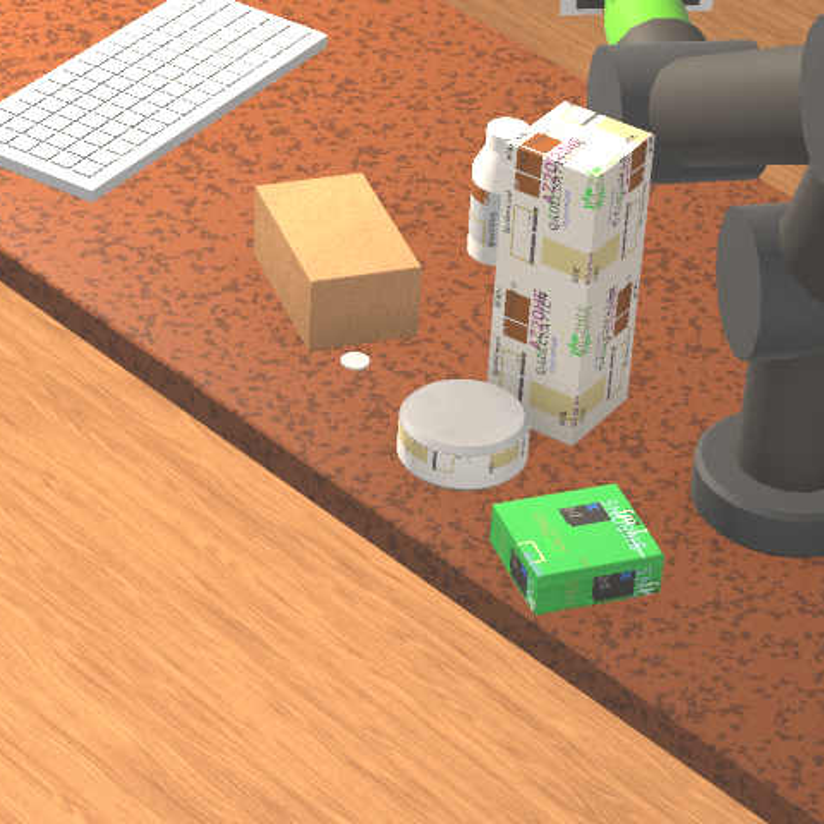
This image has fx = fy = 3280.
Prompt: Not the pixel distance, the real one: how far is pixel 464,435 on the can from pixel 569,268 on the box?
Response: Approx. 0.13 m.

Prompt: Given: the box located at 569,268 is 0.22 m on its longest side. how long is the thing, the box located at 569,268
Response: 0.22 m.

